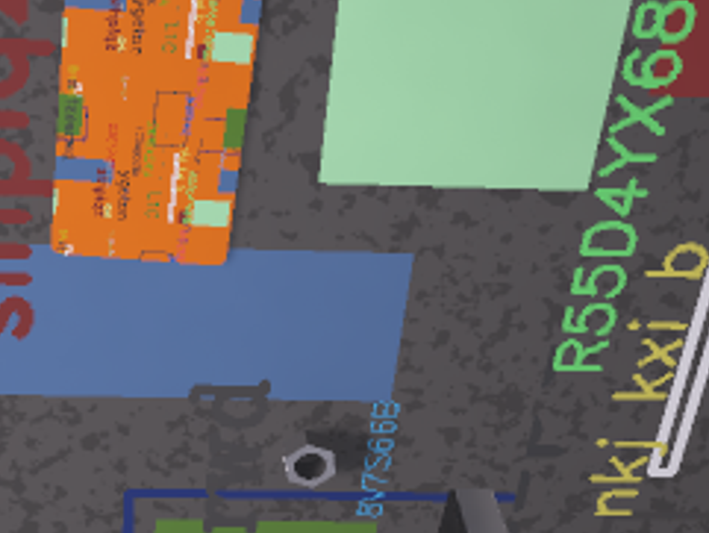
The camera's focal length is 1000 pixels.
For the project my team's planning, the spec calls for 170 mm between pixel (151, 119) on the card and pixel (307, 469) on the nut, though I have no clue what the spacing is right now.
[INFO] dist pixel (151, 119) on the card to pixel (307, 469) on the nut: 137 mm.
